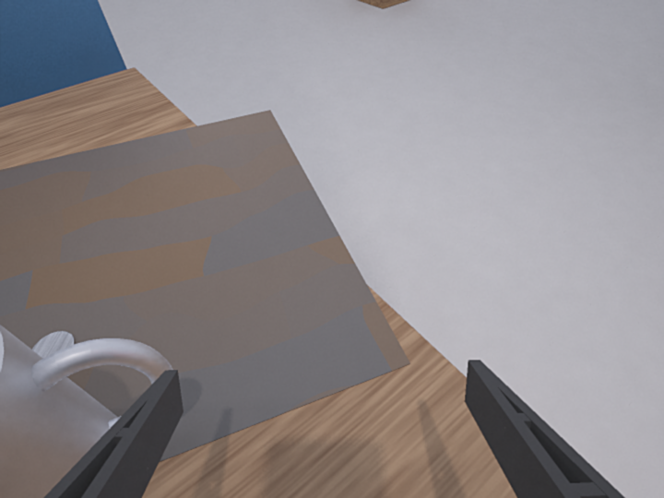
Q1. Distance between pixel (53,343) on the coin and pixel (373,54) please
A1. 2.172 meters

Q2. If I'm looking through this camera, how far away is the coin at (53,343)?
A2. 0.243 meters

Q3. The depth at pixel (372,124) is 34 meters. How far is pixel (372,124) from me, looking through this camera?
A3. It looks closer to 1.617 meters, so I'd double-check that 34 meters.

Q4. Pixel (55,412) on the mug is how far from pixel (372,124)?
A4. 1.605 meters

